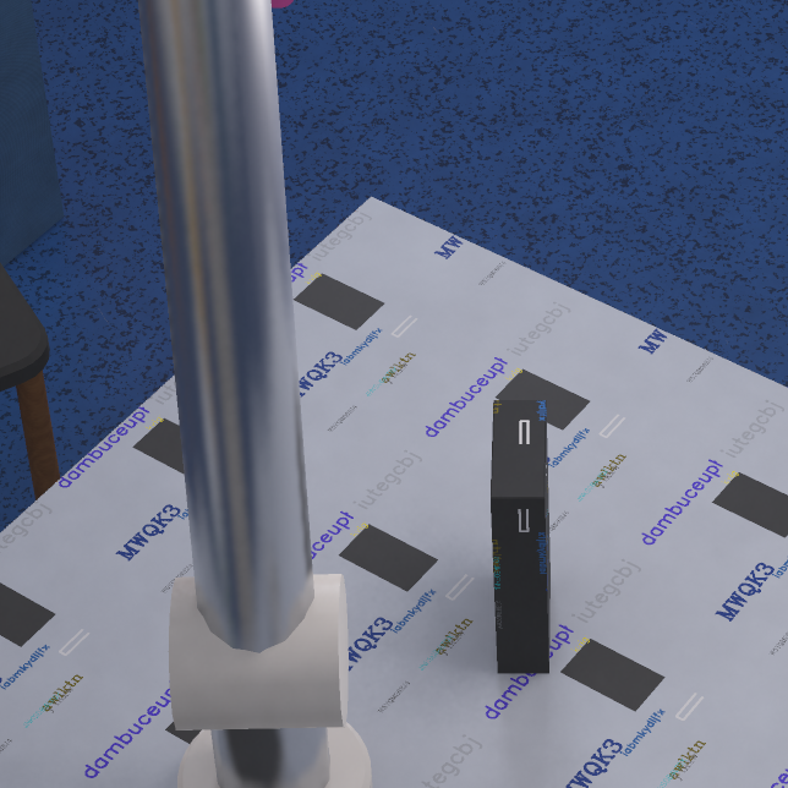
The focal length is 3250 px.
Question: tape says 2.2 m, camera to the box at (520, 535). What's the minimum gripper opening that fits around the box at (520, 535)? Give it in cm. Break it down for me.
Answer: Depth: about 220.0 cm (given)
Edge pixels: (492, 537), (549, 535)
Apparent span = sqrt((549 - 492)^2 + (537 - 535)^2) = 57 px
Real span = depth * apparent span / focal length = 220.0 * 57 / 3250 = 3.9 cm
